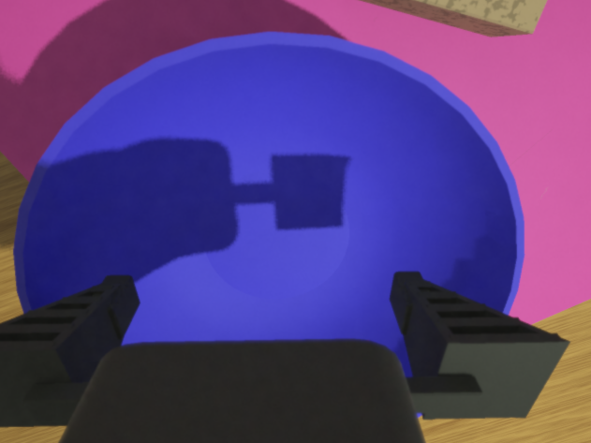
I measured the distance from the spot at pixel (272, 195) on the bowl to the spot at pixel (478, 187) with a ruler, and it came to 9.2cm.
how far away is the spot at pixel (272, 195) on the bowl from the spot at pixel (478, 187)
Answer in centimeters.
9.2 centimeters
